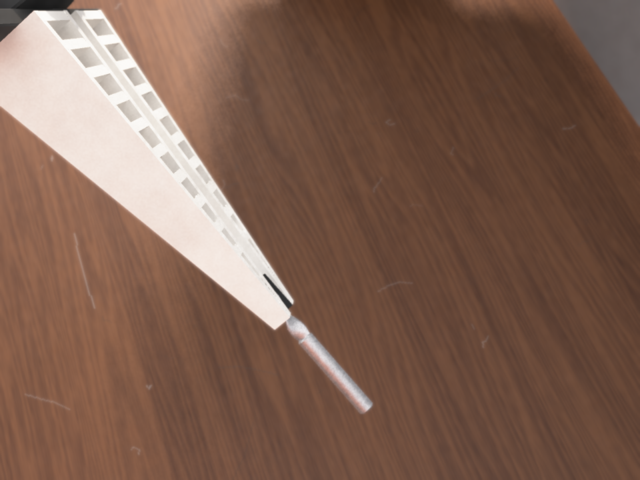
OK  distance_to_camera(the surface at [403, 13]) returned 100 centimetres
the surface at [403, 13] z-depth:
100 centimetres.
